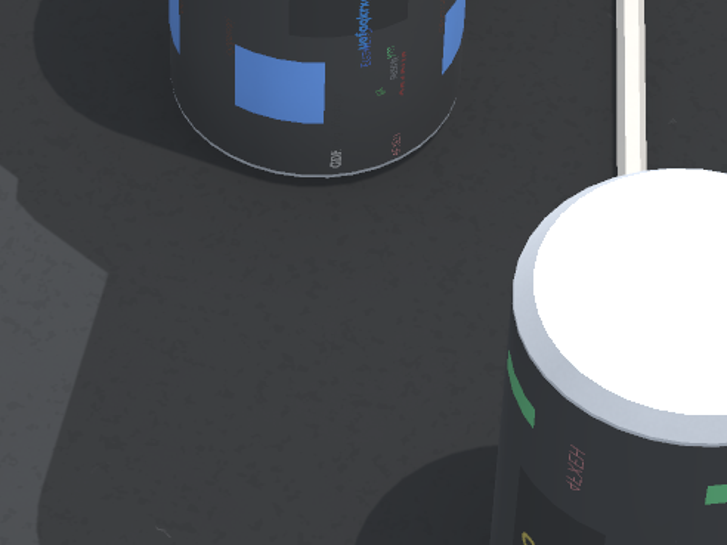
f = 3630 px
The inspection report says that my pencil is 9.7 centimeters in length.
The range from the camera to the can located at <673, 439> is 72.2 centimeters.
